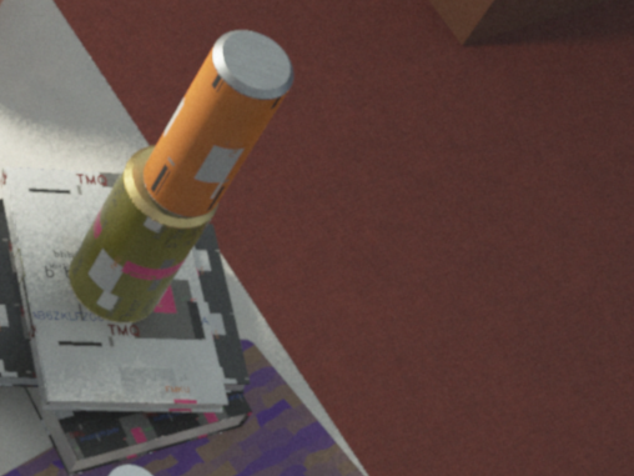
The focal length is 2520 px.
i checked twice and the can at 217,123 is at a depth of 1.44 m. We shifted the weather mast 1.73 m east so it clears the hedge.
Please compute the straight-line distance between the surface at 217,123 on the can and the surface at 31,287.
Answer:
approximately 0.21 m
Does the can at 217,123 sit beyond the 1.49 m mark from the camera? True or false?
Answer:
false
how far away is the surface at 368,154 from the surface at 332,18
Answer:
approximately 0.19 m
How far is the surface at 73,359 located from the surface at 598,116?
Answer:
approximately 1.51 m
